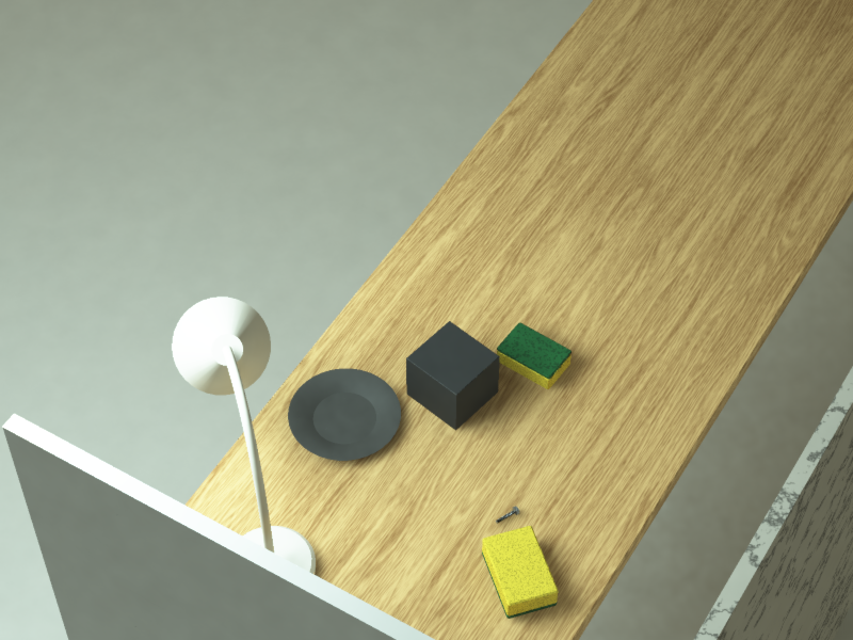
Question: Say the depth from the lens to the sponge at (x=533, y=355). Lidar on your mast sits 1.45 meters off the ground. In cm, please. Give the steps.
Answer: Real size ~ 9.5 cm
Edge pixels: (504, 339), (562, 372)
Size in pixels = sqrt((562 - 504)**2 + (372 - 339)**2) = 67 px
Focal length ~ 1890 px
Depth = focal length * real size / size in pixels = 1890 * 9.5 / 67 = 268.0 cm
